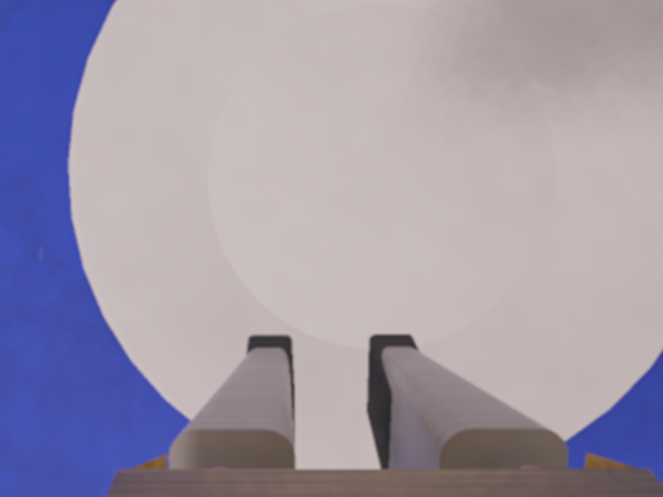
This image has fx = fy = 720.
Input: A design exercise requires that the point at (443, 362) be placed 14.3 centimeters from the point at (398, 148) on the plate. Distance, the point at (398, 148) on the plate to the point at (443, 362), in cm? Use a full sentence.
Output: Taking depth into account, the point at (398, 148) on the plate and the point at (443, 362) are 7.5 centimeters apart.
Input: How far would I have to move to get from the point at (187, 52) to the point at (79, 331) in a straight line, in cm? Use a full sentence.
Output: In the real scene, the point at (187, 52) and the point at (79, 331) are separated by 11.1 centimeters, point to point.
